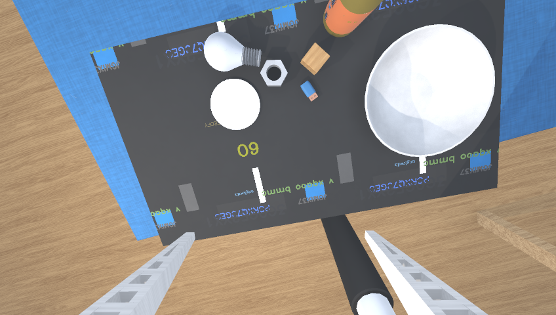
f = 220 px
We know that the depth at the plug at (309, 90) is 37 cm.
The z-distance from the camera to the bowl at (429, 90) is 37.2 cm.
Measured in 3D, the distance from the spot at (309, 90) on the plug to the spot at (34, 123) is 175.2 cm.
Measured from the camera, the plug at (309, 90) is 37 cm away.
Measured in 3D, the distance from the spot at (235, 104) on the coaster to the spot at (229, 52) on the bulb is 8.7 cm.
